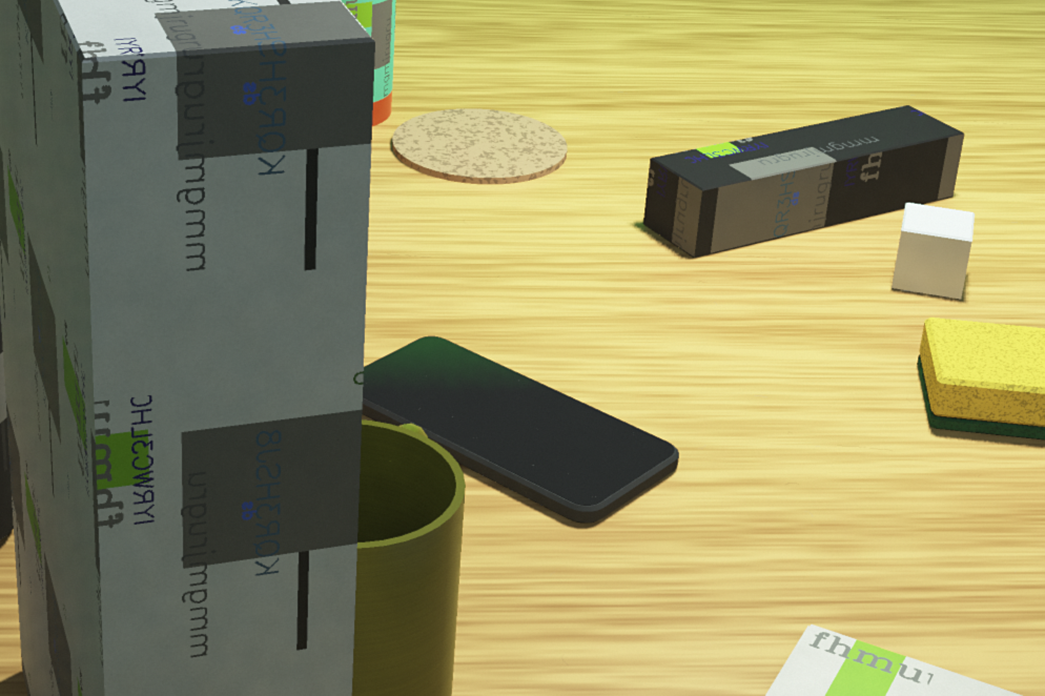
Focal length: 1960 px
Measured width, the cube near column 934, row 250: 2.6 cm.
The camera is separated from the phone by 64.7 cm.
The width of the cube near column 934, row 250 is 2.6 cm.
